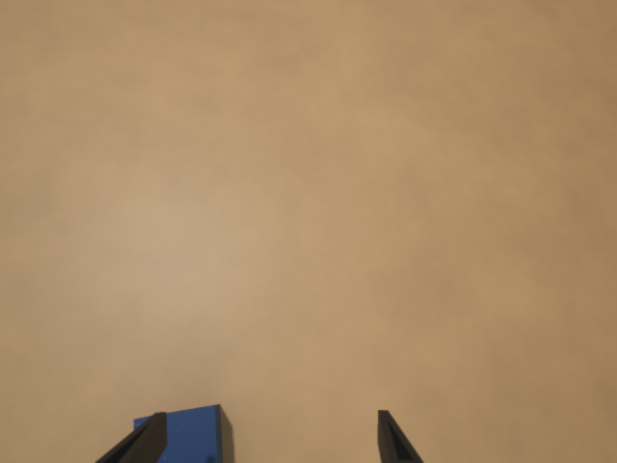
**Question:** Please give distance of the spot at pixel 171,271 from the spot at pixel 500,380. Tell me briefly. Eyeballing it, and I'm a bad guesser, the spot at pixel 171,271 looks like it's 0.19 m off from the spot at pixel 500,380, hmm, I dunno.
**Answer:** Estimated: 0.223 m.

